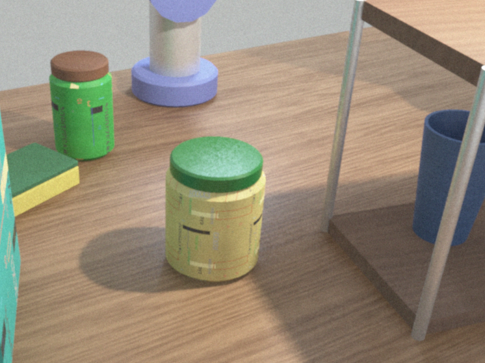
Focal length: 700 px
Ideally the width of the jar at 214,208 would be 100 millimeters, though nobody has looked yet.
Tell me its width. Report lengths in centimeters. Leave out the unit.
8.3
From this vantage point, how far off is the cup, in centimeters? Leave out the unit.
60.9
